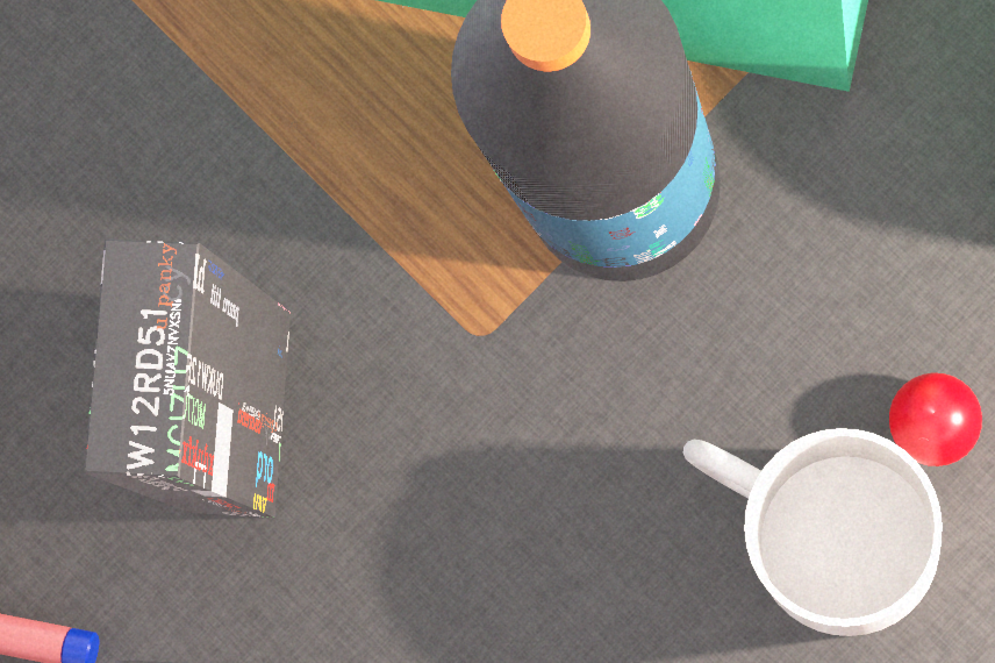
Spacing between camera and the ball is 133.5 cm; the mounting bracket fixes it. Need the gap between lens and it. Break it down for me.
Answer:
Distance from the camera = 133.5 cm (given)
No estimate is needed, so the answer is 133.5 cm.
